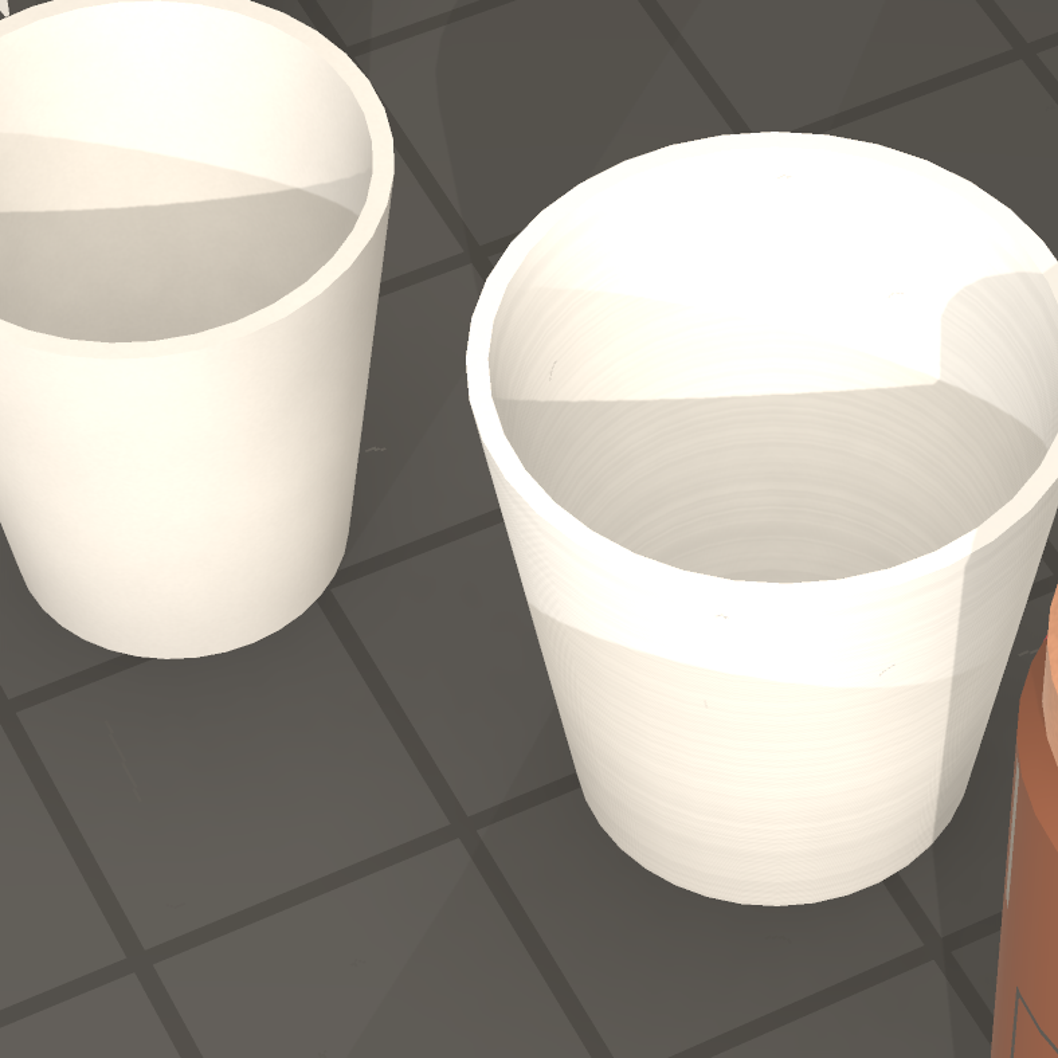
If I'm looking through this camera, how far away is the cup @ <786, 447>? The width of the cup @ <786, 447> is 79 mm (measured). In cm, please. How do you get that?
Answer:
Real size = 7.9 cm, as given
Edges: (474, 417), (1027, 597)
Size in pixels = √((1027 − 474)² + (597 − 417)²) = 582 px
Focal length ≈ 4860 px
Depth = focal length × real size ÷ size in pixels = 4860 × 7.9 ÷ 582 = 66.0 cm
